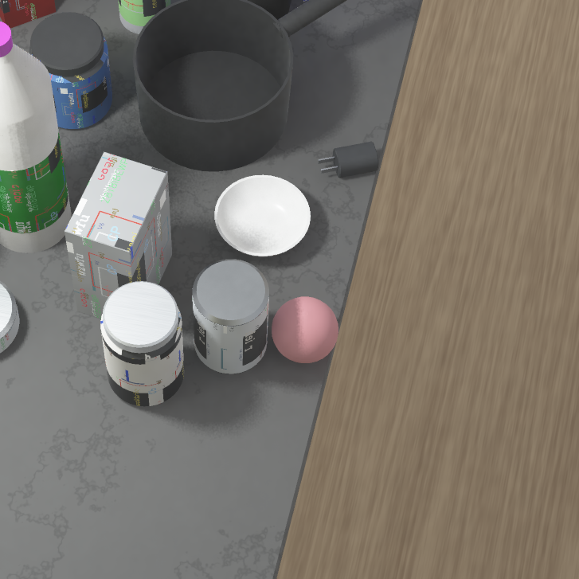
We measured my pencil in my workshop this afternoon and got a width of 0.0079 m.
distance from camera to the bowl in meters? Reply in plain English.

About 1.72 m from the camera.

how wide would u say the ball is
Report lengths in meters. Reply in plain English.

Something like 0.07 m.

